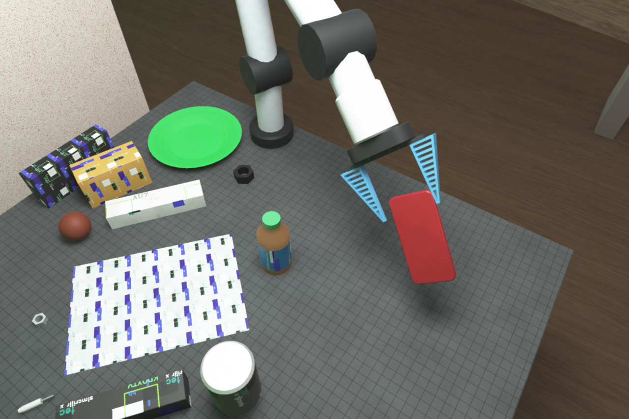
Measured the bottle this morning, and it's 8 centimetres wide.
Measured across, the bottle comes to 8 centimetres.
